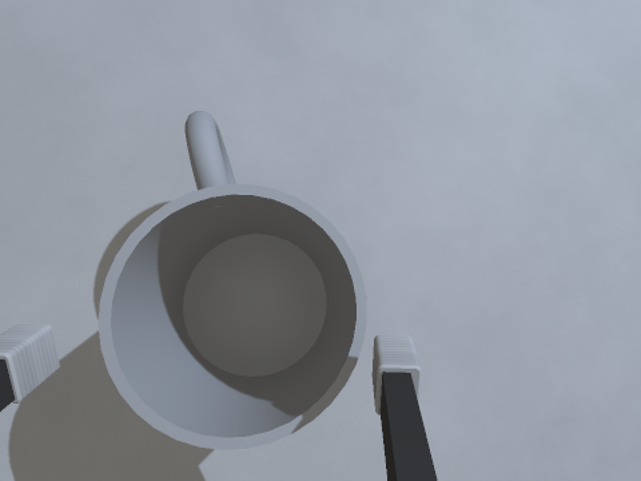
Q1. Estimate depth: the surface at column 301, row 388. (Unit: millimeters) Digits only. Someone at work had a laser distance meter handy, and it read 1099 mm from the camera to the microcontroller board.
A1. 134

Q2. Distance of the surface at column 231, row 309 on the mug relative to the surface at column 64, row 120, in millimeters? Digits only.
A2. 117

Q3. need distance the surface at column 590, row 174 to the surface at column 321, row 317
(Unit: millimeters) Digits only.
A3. 168

